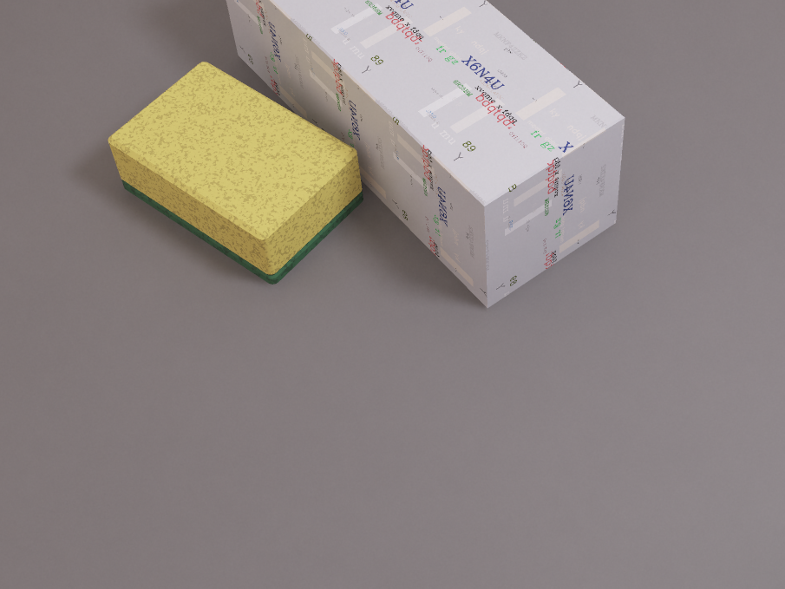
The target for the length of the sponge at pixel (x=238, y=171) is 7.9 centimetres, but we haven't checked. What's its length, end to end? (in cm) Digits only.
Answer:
10
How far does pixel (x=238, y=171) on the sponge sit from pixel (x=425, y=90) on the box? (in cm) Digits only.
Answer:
9
